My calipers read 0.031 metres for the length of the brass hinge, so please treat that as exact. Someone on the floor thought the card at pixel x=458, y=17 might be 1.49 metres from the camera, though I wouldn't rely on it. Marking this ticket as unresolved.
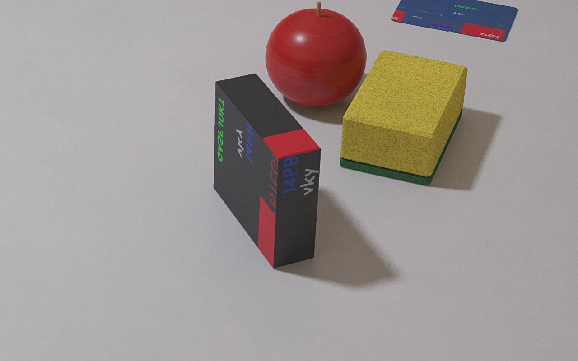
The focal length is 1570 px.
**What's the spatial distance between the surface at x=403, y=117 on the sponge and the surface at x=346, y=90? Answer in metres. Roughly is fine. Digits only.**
0.07

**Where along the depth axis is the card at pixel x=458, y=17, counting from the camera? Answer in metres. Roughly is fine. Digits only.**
1.16

